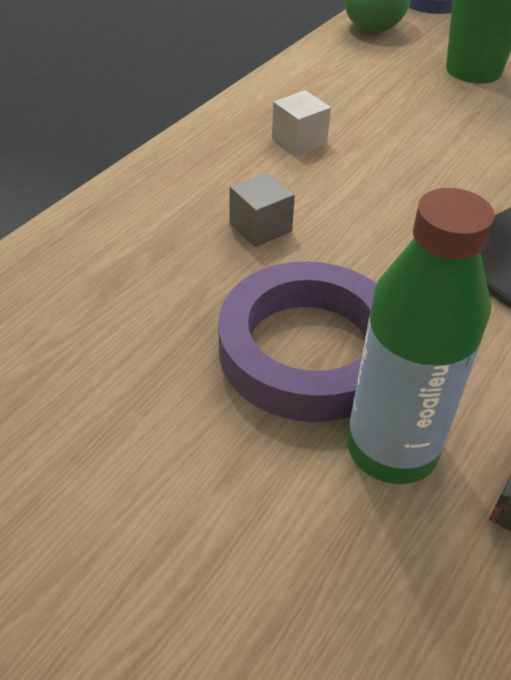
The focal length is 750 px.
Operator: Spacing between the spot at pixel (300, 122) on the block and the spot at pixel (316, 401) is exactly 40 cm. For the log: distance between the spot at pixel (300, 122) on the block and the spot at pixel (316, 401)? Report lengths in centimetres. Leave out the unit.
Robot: 40
